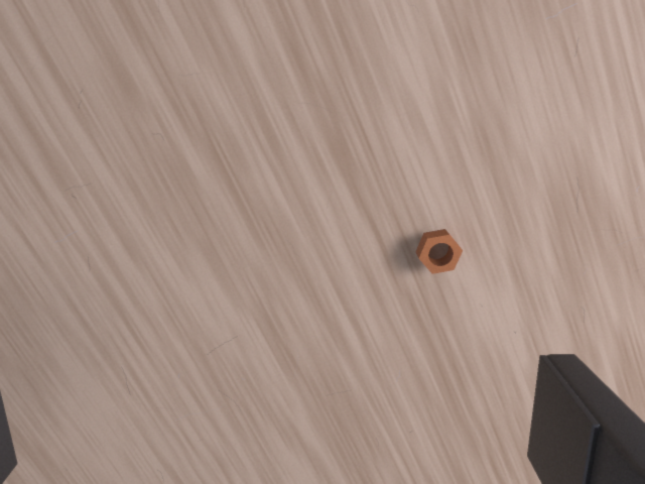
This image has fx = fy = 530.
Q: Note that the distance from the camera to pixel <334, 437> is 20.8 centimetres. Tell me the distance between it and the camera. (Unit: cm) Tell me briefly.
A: 20.8 centimetres from the camera.
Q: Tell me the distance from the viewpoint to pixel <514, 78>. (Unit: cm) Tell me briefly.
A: That's 16.6 centimetres.
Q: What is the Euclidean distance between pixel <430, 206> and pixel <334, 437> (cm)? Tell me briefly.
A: It comes to 9.8 centimetres.
